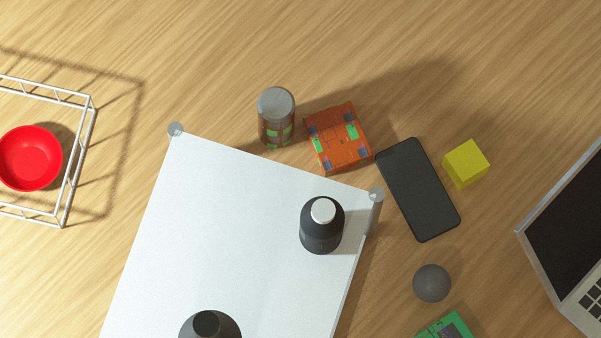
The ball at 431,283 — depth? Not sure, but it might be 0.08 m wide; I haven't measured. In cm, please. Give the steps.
Physical size ≈ 5.4 cm
Endpoints: (412, 283), (451, 283)
Size in the image = 451 − 412 = 39 px
Focal length ≈ 1660 px
Depth = focal length × physical size / size in the image = 1660 × 5.4 / 39 = 229.8 cm
